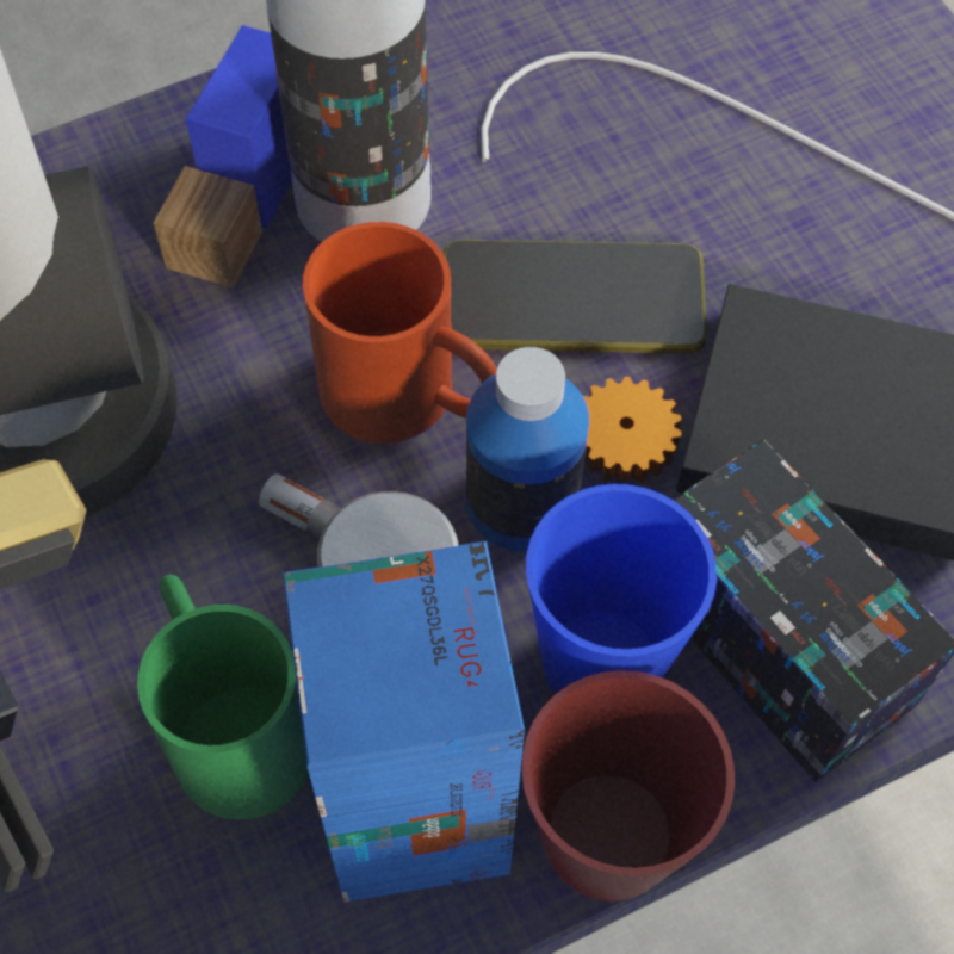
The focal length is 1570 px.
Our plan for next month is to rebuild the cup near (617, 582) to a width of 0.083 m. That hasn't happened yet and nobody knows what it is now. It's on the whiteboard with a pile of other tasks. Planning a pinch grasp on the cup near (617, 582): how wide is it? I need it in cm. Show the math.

Depth ≈ 67.4 cm
Opposite edges: (531, 596), (716, 567)
Size in the image = √((716 − 531)² + (596 − 567)²) = 187 px
True size = depth × size in the image ÷ focal length = 67.4 × 187 ÷ 1570 = 8.0 cm
